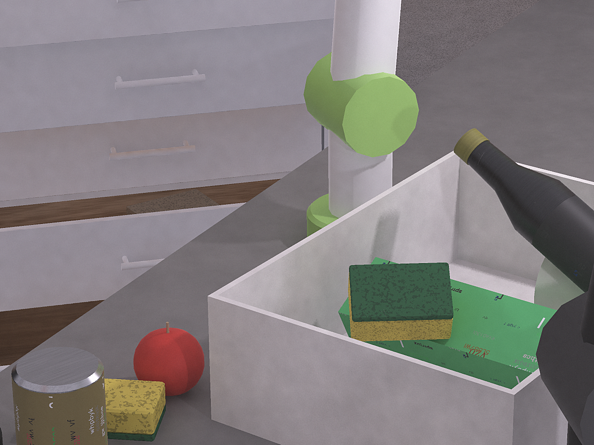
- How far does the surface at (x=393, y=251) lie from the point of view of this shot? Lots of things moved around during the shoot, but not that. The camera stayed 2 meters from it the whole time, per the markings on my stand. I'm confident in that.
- 2 meters, as you mentioned.
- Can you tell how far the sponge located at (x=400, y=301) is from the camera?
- 1.8 meters from the camera.
